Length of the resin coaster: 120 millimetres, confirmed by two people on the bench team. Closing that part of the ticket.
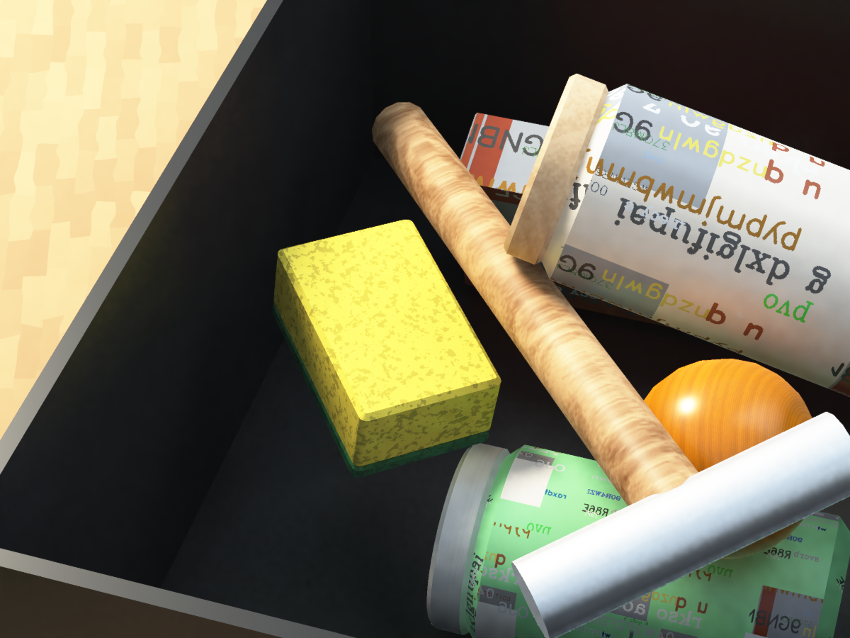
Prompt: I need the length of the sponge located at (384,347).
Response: Approximately 92 millimetres.

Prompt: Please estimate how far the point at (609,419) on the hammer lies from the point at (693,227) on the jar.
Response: Approximately 79 millimetres.

